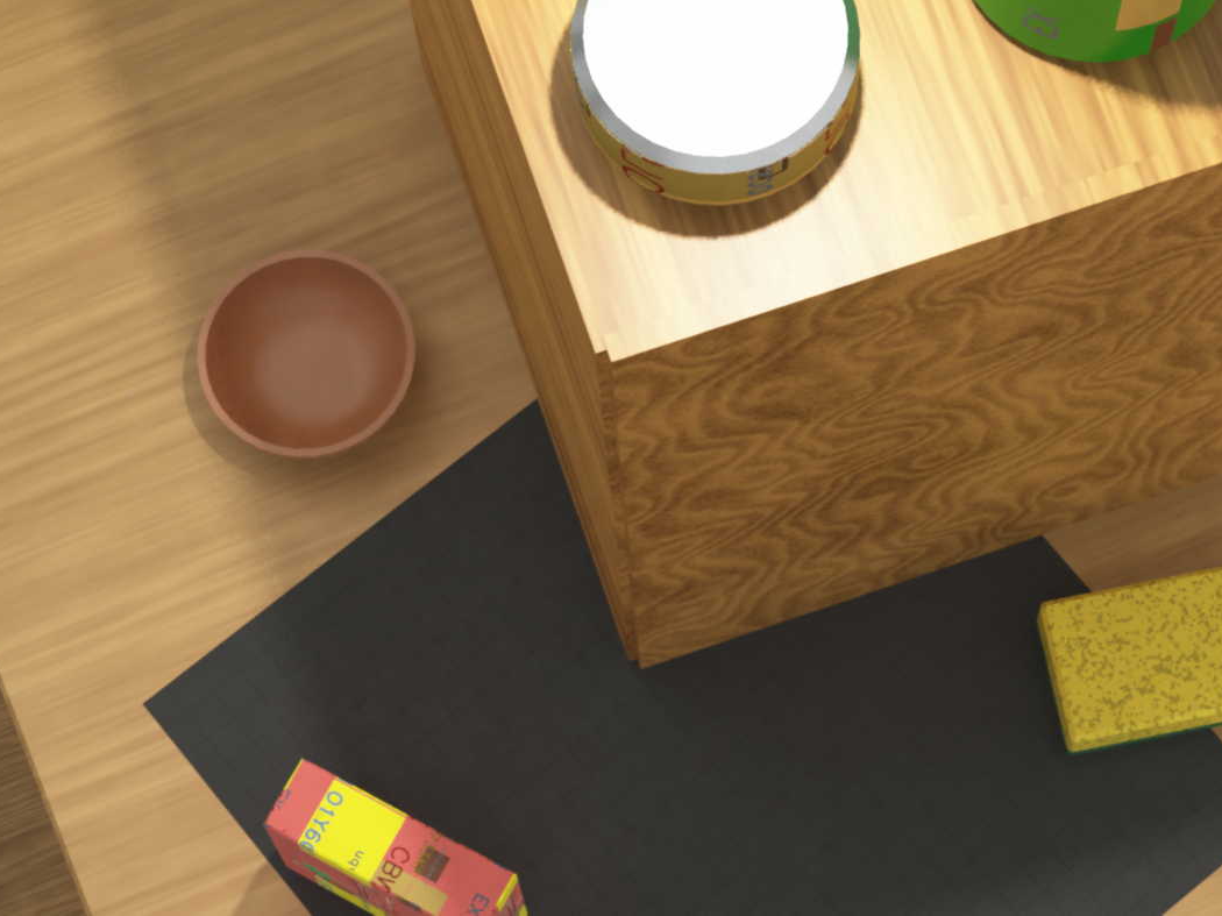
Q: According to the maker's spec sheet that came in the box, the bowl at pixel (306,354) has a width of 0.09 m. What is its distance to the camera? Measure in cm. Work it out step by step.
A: Actual size = 9.0 cm (from the question)
Edges: (198, 354), (413, 354)
Apparent size = 413 − 198 = 215 px
Focal length ≈ 4110 px
Depth = focal length × actual size / apparent size = 4110 × 9.0 / 215 = 172.0 cm
